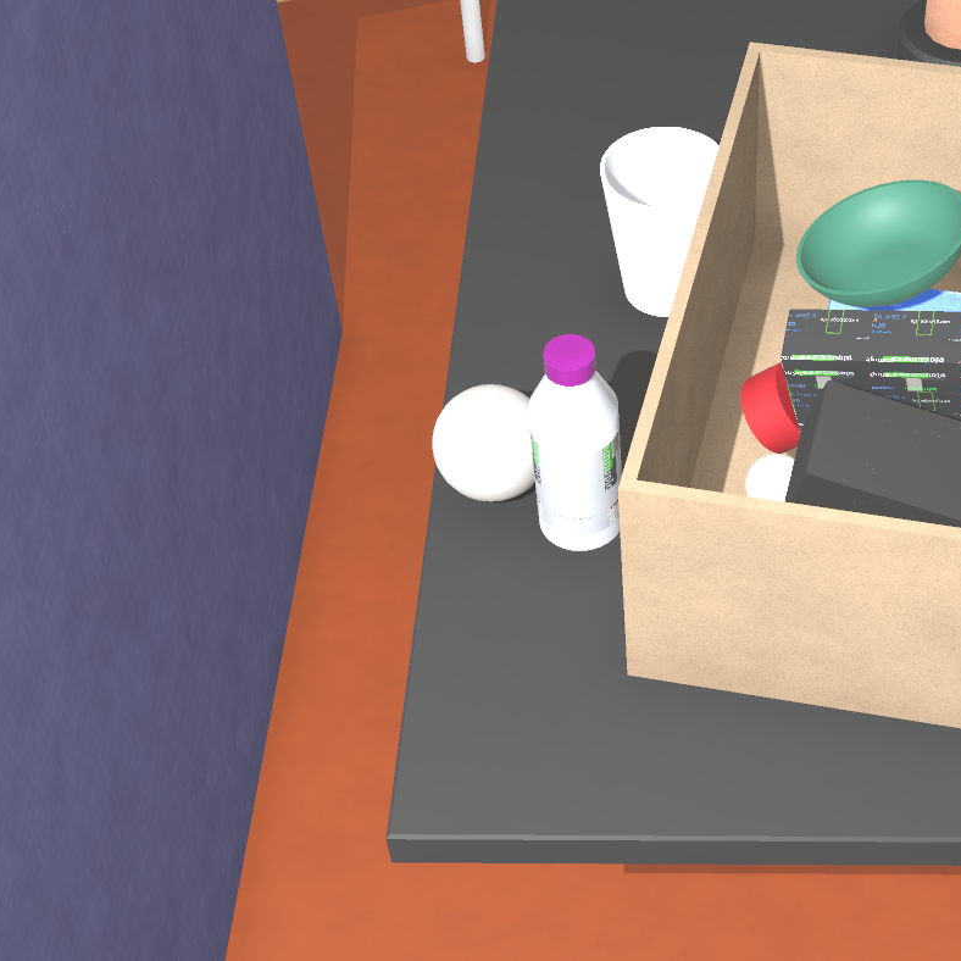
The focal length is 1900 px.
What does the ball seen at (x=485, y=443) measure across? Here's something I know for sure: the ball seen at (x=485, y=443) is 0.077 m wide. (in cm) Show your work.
Physical size = 7.7 cm (as stated)
There's nothing to calculate: the width is 7.7 cm.
